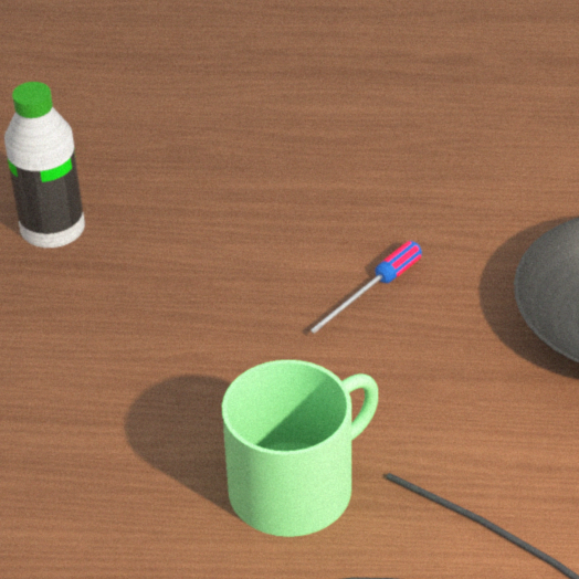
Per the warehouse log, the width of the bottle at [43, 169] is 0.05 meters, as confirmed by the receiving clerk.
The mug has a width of 0.09 meters.
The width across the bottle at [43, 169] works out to 0.05 meters.
